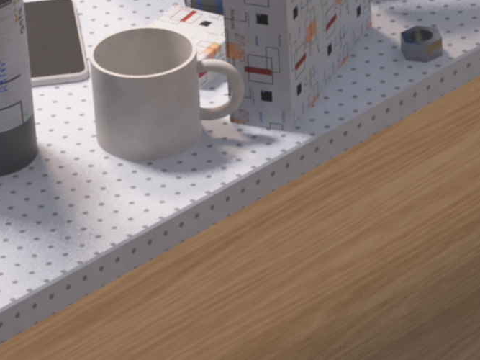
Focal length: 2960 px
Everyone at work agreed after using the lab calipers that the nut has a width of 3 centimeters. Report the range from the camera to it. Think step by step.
Real size: about 3.0 cm, as given
Opposite edges: (401, 43), (442, 43)
Size in the image = 442 - 401 = 41 px
Depth = focal length * real size / size in the image = 2960 * 3.0 / 41 = 216.6 cm
